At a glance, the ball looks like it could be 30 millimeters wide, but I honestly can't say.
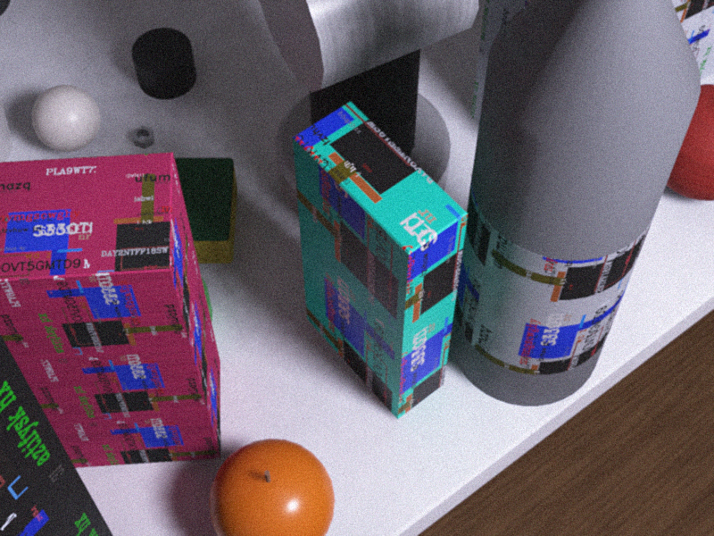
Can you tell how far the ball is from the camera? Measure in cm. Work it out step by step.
Physical size ~ 4.2 cm
Opposite edges: (32, 118), (100, 118)
Size in the image = 100 - 32 = 68 px
Focal length ~ 1130 px
Distance = focal length * physical size / size in the image = 1130 * 4.2 / 68 = 69.8 cm
